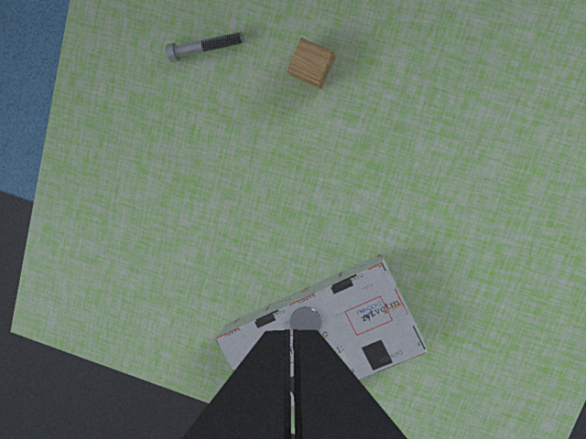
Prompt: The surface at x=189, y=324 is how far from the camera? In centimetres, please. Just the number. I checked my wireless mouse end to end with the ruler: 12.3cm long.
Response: 36.3

